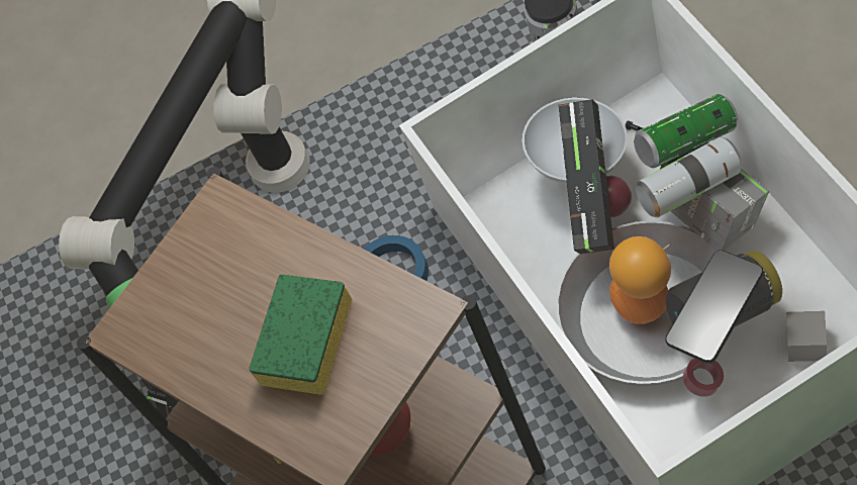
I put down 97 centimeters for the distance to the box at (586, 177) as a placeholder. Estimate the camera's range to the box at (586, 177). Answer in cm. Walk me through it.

Real size: about 19.9 cm
Edge pixels: (577, 102), (594, 251)
Size in the image = sqrt((594 - 577)^2 + (251 - 102)^2) = 150 px
Focal length: about 1560 px
Distance = focal length * real size / size in the image = 1560 * 19.9 / 150 = 207.0 cm
